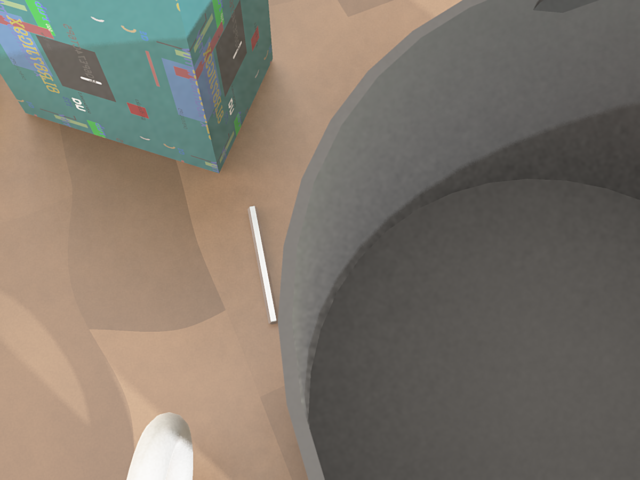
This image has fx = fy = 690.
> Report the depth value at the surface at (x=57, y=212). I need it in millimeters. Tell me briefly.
284 millimeters or so.
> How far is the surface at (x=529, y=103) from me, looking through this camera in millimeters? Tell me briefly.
239 millimeters, roughly.
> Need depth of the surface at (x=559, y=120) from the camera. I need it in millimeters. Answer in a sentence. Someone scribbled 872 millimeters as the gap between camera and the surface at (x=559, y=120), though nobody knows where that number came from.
It's about 251 millimeters away.
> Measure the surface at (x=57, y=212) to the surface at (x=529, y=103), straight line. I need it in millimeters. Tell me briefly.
Looks like 189 millimeters.
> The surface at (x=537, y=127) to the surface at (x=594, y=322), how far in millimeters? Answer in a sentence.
That's roughly 77 millimeters.
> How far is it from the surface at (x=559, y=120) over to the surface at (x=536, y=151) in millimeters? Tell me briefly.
About 20 millimeters, straight-line.
